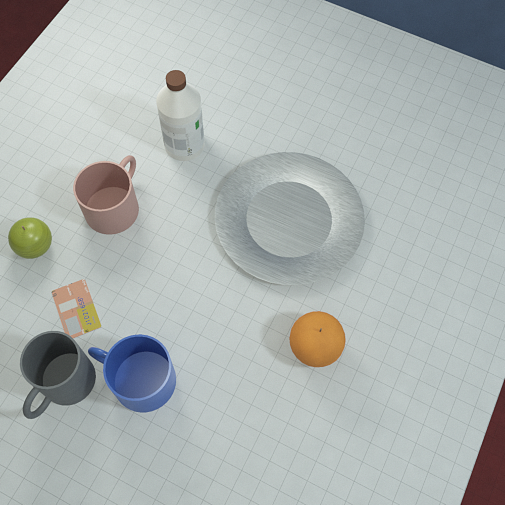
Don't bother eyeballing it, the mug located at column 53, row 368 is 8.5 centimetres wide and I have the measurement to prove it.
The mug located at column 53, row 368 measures 8.5 centimetres across.
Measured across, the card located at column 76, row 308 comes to 5.3 centimetres.
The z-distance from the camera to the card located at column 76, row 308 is 101.4 centimetres.
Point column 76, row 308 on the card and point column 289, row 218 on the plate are 36.7 centimetres apart.
